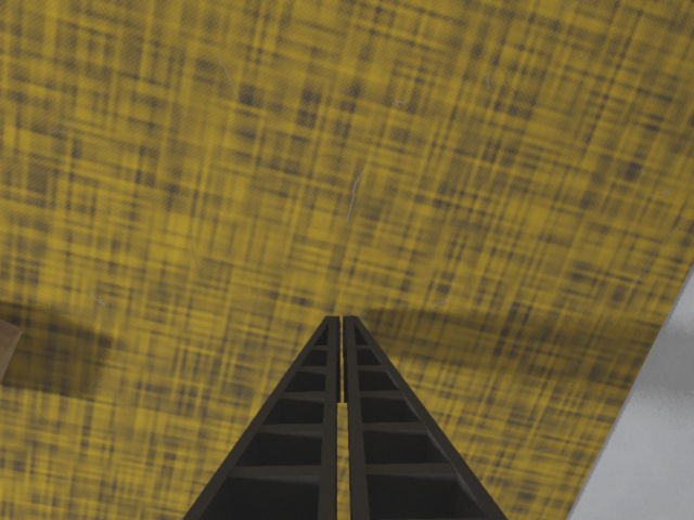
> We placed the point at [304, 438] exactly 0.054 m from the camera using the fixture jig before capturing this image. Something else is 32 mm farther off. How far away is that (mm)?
That would be 86 mm.
